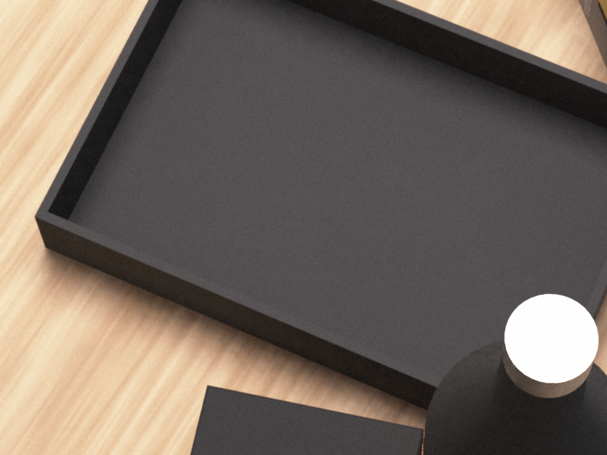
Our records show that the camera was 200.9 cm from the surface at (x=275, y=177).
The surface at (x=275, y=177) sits 200.9 cm from the camera.
